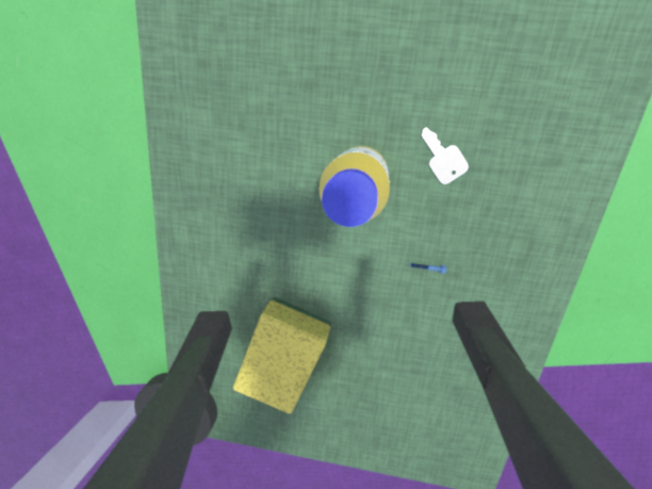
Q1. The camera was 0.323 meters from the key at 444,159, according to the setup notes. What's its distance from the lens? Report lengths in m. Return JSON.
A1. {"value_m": 0.323}

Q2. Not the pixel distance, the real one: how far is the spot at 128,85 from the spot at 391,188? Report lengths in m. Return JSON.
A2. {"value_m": 0.287}

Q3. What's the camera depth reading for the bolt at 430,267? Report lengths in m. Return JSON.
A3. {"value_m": 0.359}

